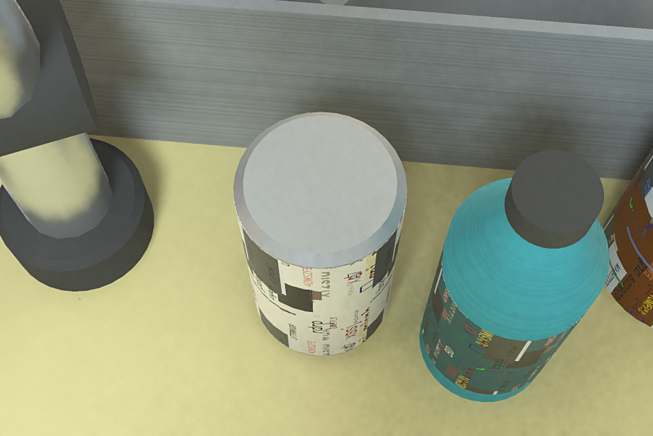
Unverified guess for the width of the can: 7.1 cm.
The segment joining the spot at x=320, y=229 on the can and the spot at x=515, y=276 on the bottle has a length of 7.2 cm.
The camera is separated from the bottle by 32.1 cm.
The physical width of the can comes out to 6.4 cm.
